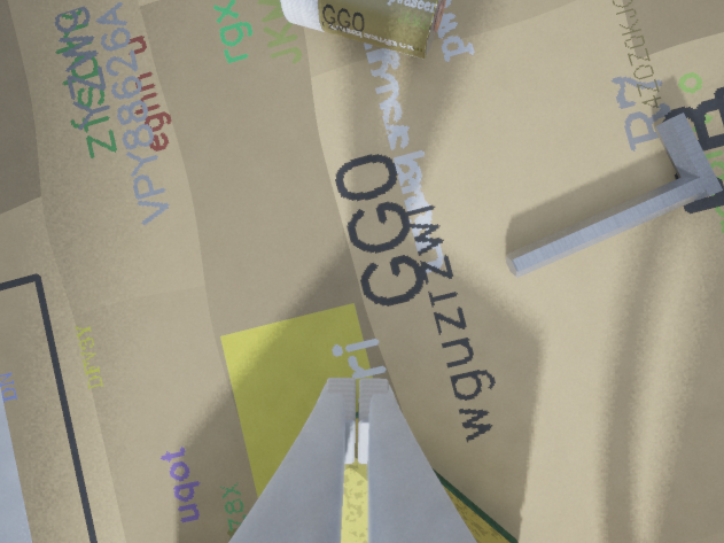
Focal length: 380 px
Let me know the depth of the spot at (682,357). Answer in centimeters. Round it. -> 13 cm, roughly.
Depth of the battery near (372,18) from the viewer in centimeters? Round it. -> Close to 12 cm.
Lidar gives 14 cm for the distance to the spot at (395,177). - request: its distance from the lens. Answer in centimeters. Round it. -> The answer is 14 cm.
